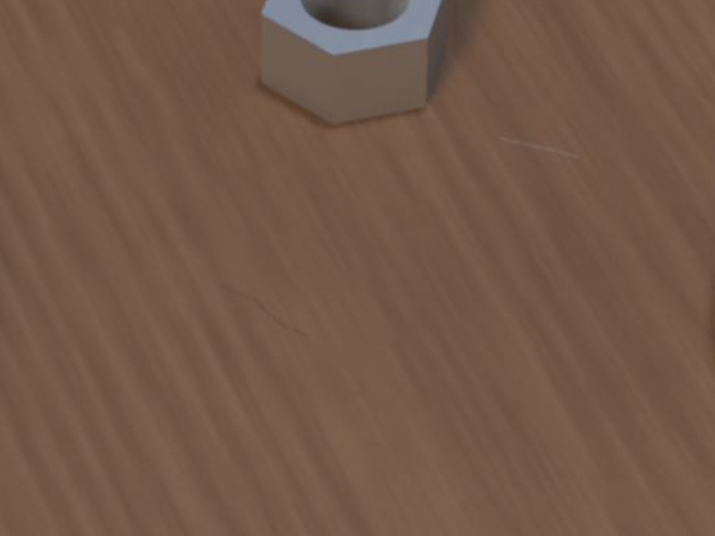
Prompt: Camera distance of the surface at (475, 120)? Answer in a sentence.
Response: The distance from the camera to the surface at (475, 120) is 0.554m.

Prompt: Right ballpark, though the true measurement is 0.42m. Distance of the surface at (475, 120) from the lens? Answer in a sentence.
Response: In camera coordinates, the surface at (475, 120) has a depth of 0.42m.

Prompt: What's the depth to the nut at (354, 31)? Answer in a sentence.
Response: The camera is separated from the nut at (354, 31) by 0.417m.

